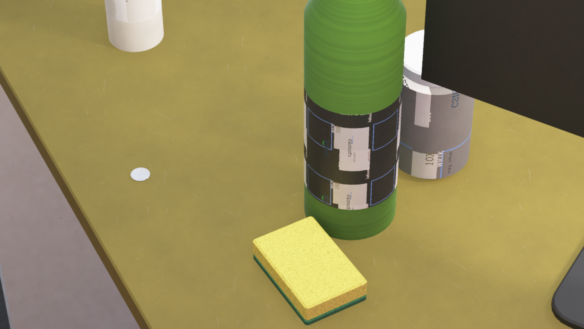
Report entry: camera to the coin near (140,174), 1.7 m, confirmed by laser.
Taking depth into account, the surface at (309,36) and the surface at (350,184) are 0.2 m apart.
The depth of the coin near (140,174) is 1.7 m.
